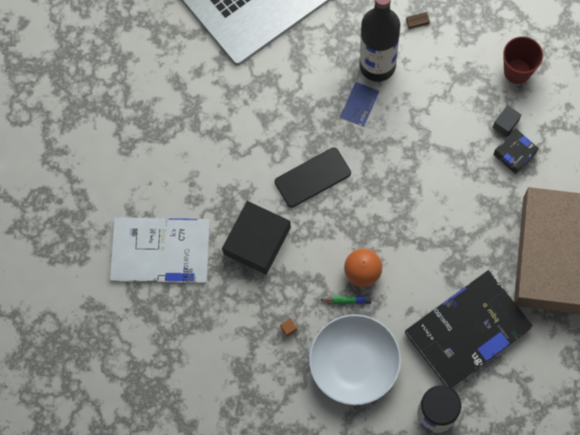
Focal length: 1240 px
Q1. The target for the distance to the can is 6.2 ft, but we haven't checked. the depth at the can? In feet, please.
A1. Roughly 7.4 ft

